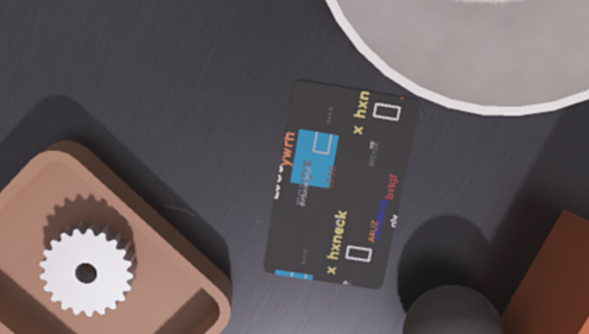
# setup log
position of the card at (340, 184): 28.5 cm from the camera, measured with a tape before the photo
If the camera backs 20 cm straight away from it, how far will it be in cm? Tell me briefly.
It works out to 48.5 cm.
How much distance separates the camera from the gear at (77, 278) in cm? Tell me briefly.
That's 27.8 cm.
